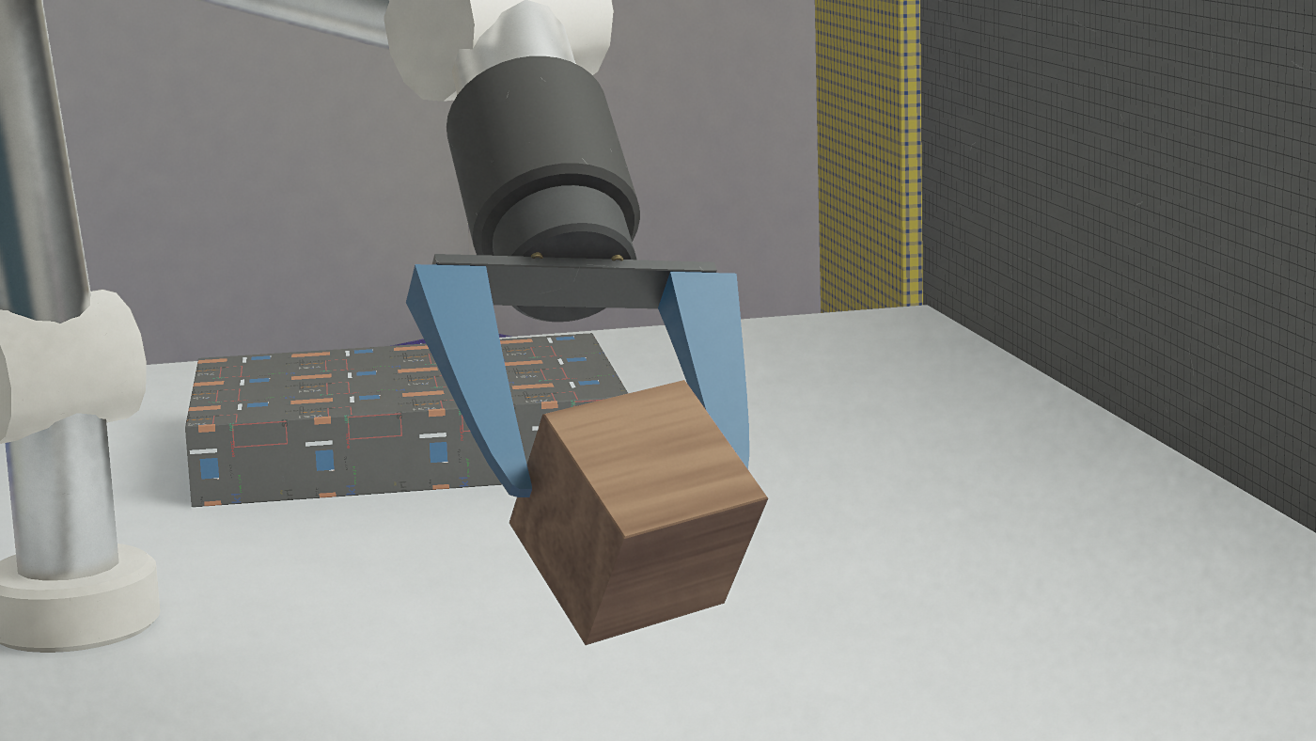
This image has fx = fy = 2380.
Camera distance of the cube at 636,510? 846 mm
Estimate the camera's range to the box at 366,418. 1538 mm
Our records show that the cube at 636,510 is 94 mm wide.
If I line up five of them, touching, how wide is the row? 470 mm
